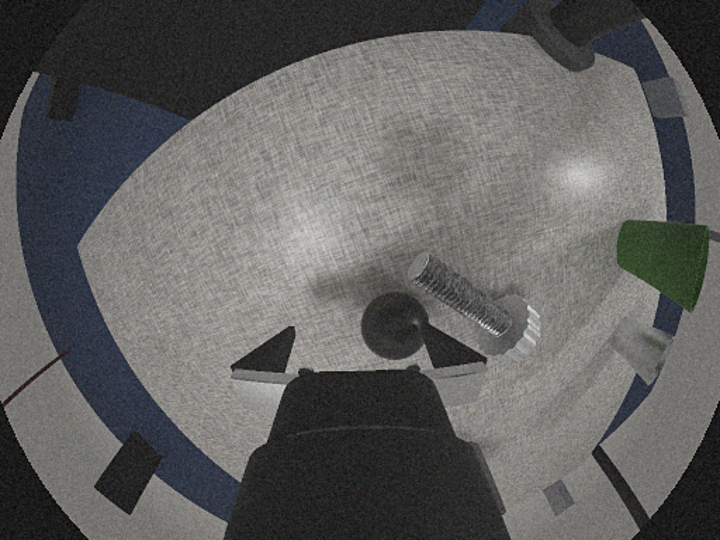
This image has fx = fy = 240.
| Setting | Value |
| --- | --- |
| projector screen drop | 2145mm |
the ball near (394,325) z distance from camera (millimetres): 123
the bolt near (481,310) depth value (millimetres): 129
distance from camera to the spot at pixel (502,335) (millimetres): 136
